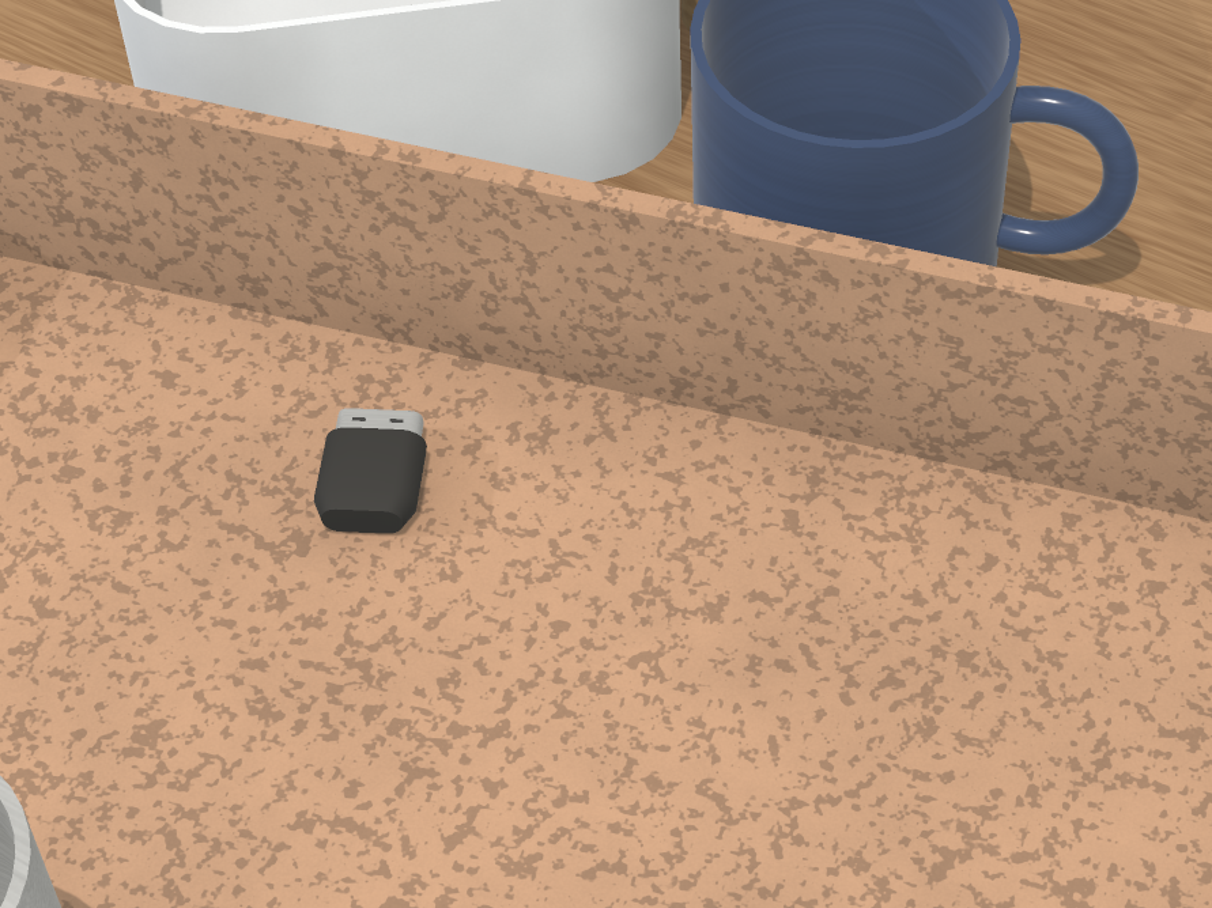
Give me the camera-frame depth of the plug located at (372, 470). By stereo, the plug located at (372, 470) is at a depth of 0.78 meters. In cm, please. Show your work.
Depth ≈ 78.0 cm, as given
Answer: 78.0 cm
